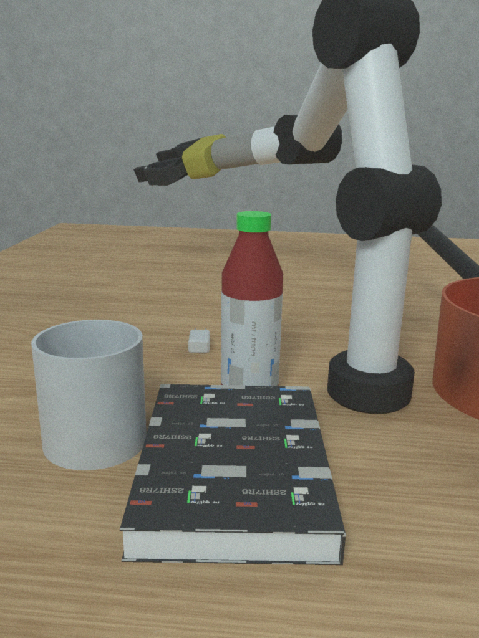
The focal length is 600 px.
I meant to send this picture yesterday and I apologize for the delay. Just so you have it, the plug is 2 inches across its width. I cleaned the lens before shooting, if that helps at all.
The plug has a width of 2 inches.
